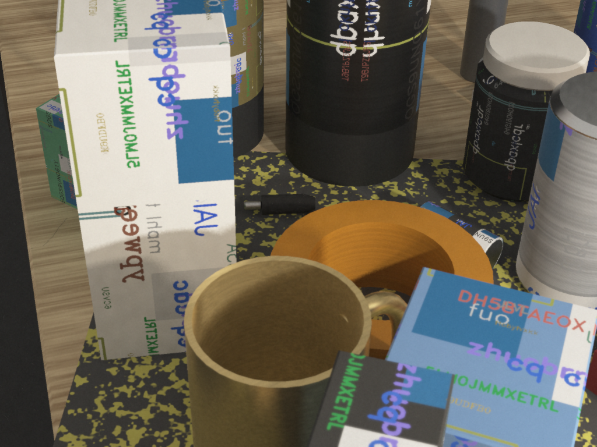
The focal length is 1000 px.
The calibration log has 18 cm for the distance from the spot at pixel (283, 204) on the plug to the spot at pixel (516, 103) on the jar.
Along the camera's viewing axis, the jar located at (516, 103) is 69.2 cm out.
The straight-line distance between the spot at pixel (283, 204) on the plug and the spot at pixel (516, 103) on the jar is 18 cm.
